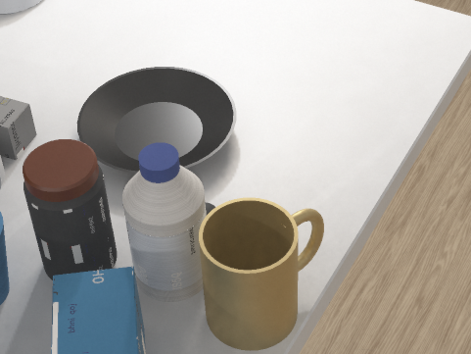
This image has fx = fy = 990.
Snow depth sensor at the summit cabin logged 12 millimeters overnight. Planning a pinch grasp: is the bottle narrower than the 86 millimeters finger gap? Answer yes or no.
yes
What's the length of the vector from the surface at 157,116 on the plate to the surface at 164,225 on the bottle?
I'd say 239 millimeters.
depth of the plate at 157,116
961 millimeters.
